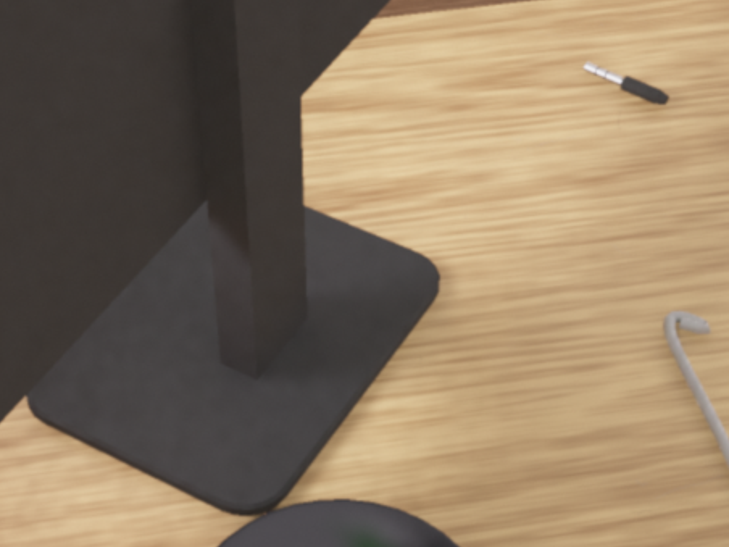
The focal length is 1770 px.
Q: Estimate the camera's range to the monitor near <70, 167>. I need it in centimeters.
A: 78.7 cm.
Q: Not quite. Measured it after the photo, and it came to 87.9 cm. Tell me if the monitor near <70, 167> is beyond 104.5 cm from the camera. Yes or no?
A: No.
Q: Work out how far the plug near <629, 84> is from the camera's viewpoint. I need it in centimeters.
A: 132.3 cm.
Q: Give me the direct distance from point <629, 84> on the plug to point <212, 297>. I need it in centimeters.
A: 37.1 cm.
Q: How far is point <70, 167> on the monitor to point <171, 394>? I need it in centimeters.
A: 26.7 cm.
